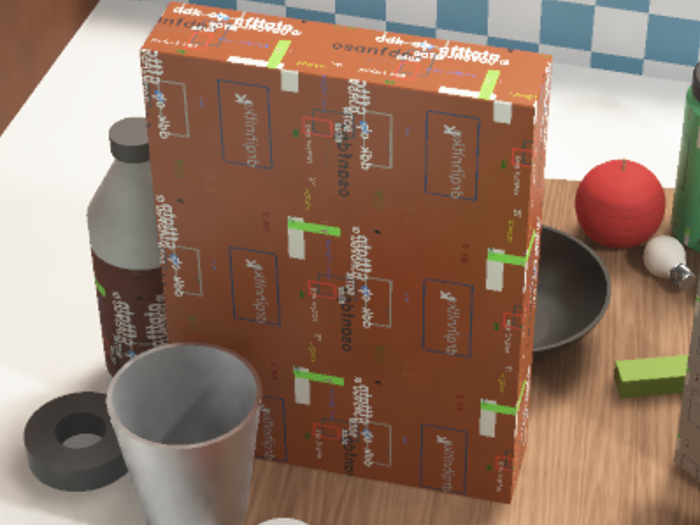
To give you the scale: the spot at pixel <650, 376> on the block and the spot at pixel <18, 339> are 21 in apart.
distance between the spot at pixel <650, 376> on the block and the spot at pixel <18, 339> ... 21 in
